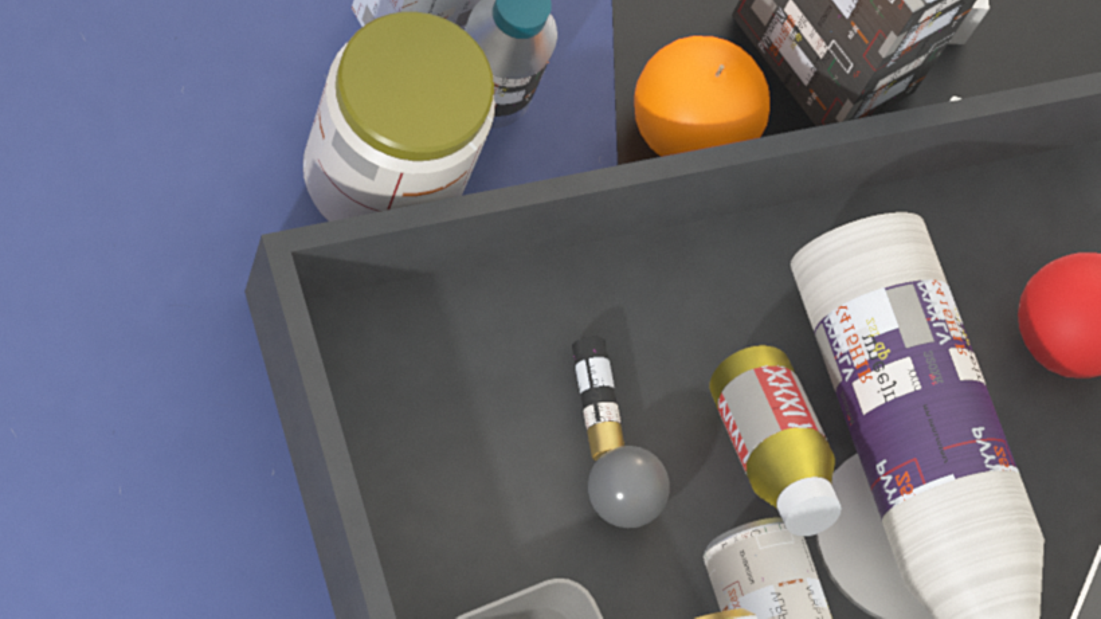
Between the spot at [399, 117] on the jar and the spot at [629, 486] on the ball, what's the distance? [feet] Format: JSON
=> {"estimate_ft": 0.7}
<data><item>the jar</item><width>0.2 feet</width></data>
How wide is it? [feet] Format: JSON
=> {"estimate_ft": 0.2}
